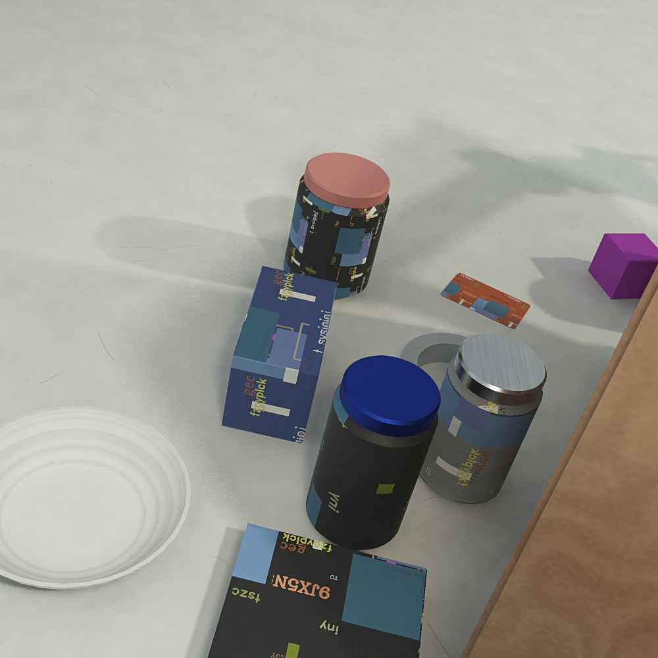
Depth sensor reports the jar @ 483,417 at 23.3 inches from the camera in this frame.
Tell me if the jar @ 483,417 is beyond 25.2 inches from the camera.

nope

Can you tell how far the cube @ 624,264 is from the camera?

34.1 inches

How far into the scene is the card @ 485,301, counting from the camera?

33.4 inches

